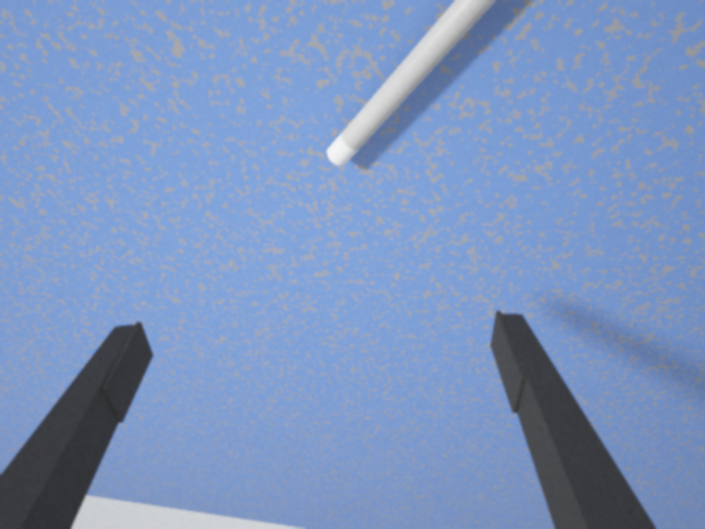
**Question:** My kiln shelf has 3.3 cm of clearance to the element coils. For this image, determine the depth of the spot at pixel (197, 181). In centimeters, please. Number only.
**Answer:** 21

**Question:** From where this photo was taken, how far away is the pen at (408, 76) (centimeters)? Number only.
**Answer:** 16

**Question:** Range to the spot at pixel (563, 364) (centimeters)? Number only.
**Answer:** 29

